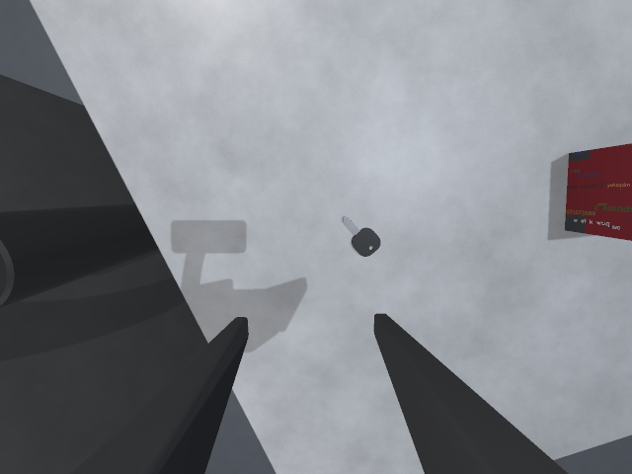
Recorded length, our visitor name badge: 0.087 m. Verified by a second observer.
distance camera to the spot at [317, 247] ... 0.243 m
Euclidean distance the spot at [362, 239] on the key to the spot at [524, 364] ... 0.21 m
